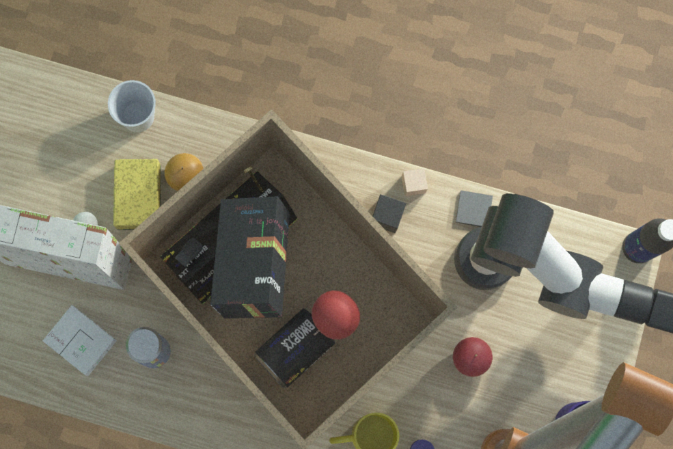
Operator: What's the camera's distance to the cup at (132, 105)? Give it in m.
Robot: 1.94 m
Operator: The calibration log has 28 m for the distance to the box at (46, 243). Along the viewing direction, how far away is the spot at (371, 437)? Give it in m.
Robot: 1.85 m
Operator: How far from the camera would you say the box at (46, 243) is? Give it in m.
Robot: About 1.61 m, going by the photo. Is 28 m a typo?
